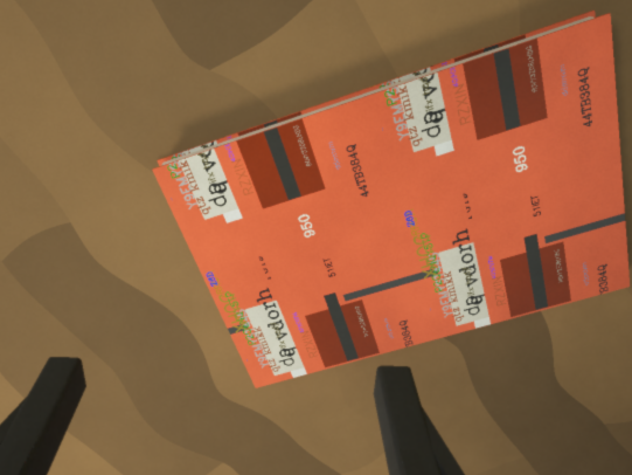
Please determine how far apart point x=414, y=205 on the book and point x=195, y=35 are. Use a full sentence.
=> In the real scene, point x=414, y=205 on the book and point x=195, y=35 are separated by 0.111 metres, point to point.
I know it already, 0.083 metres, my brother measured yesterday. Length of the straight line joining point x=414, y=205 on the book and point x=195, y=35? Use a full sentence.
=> Taking depth into account, point x=414, y=205 on the book and point x=195, y=35 are 0.083 metres apart.
